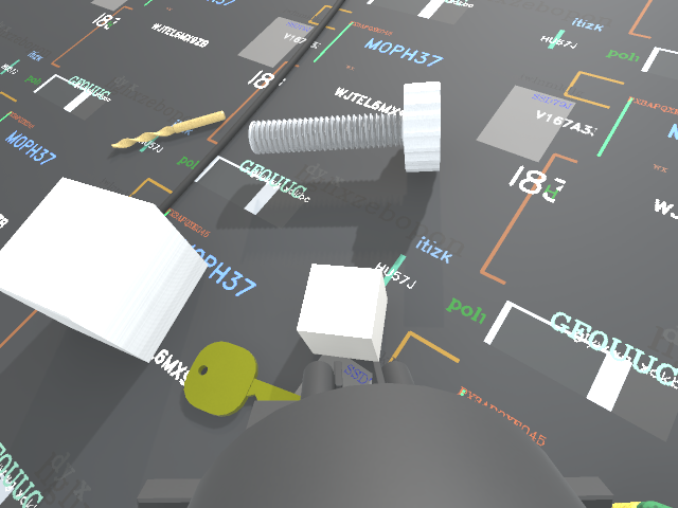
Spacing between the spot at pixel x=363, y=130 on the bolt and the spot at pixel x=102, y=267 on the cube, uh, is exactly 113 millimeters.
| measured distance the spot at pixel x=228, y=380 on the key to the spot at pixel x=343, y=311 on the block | 54 millimeters |
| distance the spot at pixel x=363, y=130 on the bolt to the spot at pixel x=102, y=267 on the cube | 113 millimeters |
